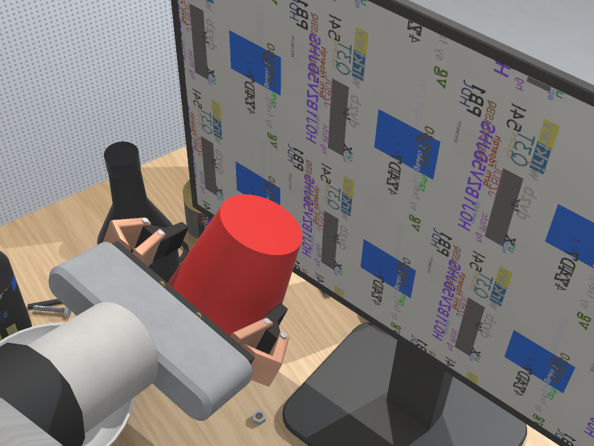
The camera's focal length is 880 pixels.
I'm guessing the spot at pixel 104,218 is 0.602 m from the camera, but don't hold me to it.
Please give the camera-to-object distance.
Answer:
1.122 m
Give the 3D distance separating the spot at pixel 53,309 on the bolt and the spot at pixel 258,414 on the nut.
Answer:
0.271 m
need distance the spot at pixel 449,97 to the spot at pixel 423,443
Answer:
0.437 m
